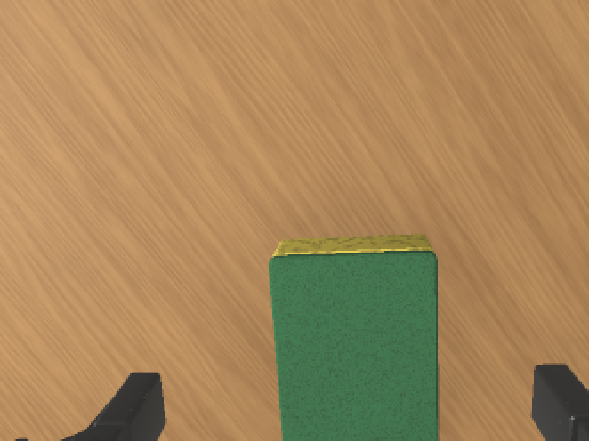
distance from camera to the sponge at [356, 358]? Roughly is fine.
23 cm.

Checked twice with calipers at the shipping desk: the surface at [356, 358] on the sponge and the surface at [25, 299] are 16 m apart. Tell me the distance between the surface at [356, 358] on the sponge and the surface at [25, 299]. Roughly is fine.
16 m can't be right. It looks like about 16 cm.

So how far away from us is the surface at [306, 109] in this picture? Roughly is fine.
25 cm.

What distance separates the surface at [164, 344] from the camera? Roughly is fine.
28 cm.

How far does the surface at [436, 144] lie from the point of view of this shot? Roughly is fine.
25 cm.

